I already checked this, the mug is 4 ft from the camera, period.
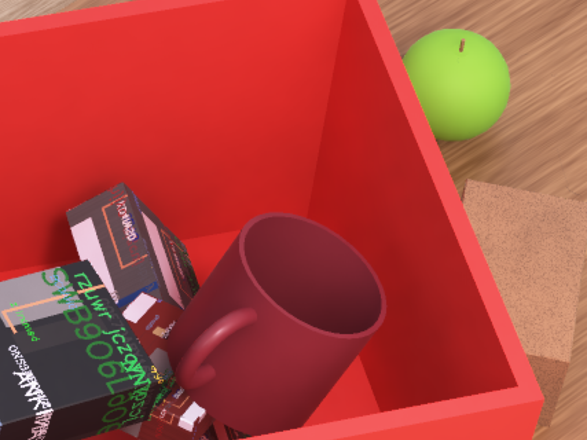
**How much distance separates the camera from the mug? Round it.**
4 ft

